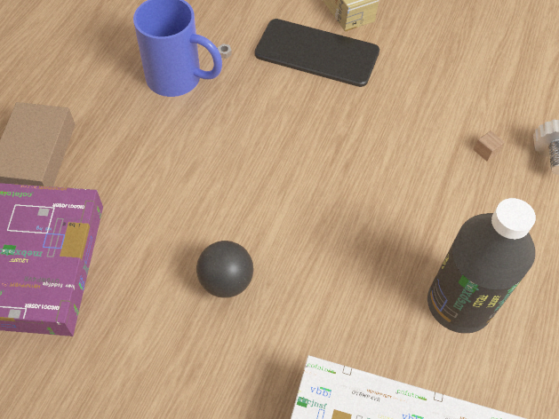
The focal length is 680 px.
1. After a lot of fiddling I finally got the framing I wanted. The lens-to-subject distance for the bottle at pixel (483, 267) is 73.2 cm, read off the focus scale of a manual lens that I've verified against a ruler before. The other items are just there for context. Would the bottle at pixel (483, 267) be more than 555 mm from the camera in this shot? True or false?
true
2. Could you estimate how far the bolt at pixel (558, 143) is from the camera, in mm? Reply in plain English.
972 mm from the camera.
